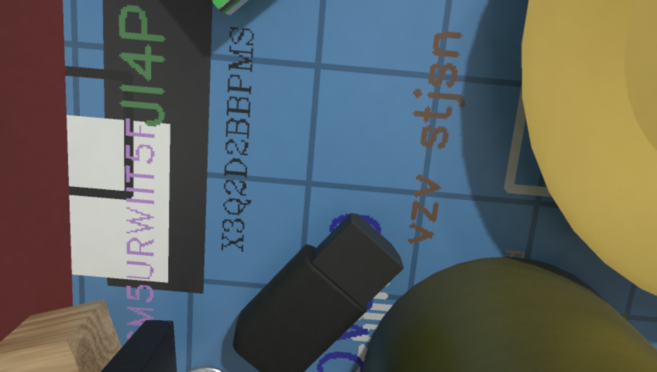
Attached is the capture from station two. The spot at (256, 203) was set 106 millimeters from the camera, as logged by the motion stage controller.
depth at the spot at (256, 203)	106 millimeters
